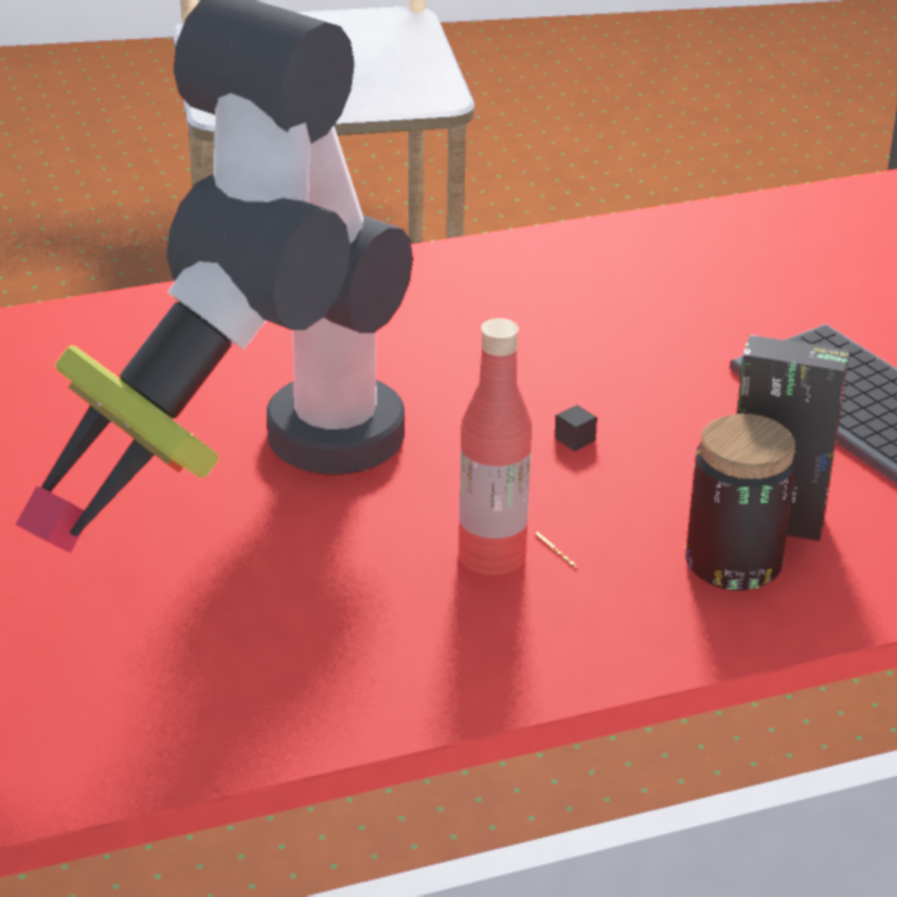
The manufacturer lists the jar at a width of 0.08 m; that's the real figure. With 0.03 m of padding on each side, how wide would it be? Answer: 0.14 m.
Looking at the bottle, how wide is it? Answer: 0.06 m.
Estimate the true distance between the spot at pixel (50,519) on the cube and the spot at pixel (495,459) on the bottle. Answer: 0.36 m.
